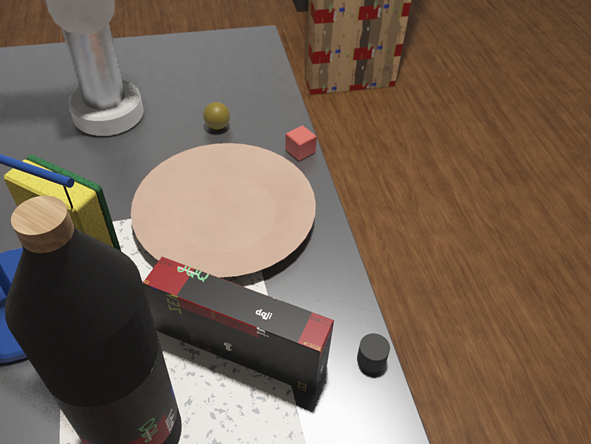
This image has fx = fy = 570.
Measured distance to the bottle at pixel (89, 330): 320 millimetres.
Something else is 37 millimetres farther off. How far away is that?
357 millimetres
